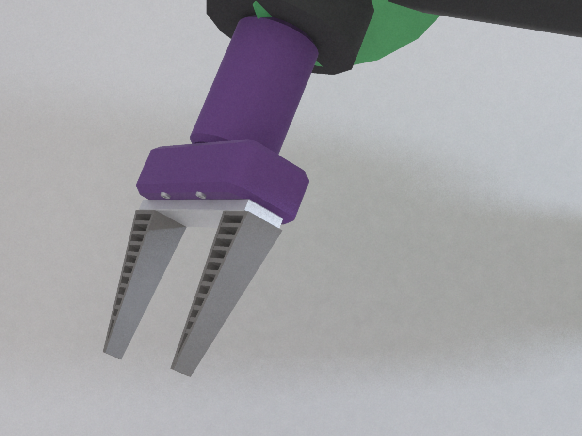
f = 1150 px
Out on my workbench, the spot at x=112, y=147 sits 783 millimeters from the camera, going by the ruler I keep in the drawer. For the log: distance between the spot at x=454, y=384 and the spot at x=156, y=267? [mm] The distance from the spot at x=454, y=384 to the spot at x=156, y=267 is 200 millimeters.
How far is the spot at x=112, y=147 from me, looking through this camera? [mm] The depth of the spot at x=112, y=147 is 783 millimeters.
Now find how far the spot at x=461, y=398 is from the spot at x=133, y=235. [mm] From the spot at x=133, y=235 to the spot at x=461, y=398 it is 216 millimeters.
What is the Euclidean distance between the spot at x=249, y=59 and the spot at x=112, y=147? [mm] Measured point to point, the spot at x=249, y=59 and the spot at x=112, y=147 are 254 millimeters apart.
